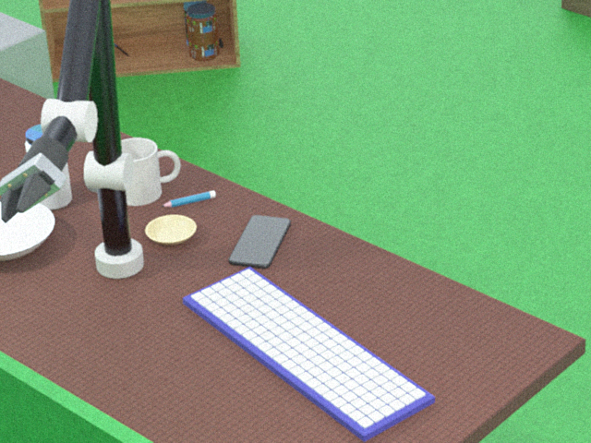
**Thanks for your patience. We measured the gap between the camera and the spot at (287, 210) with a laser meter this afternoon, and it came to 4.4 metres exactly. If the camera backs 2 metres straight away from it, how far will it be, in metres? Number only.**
6.4

